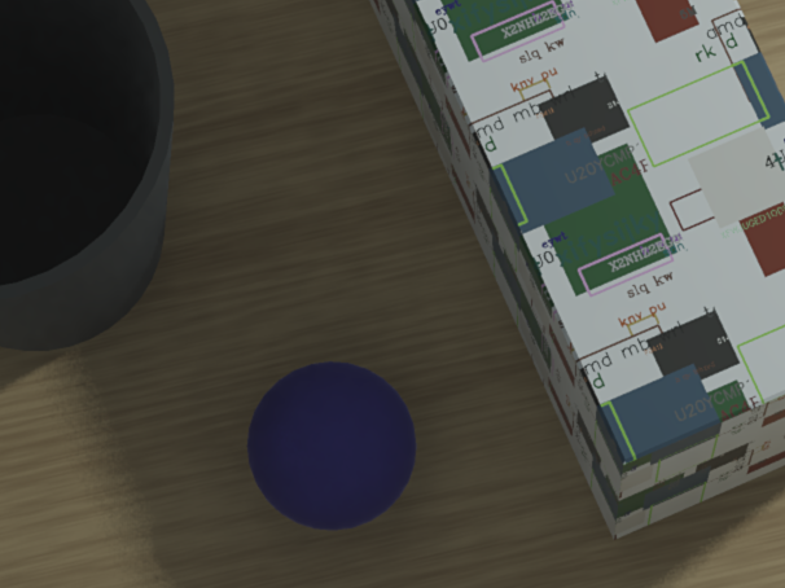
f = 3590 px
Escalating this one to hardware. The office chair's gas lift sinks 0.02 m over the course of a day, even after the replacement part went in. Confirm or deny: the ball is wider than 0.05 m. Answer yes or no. no
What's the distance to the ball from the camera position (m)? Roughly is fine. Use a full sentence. In camera coordinates, the ball has a depth of 0.83 m.
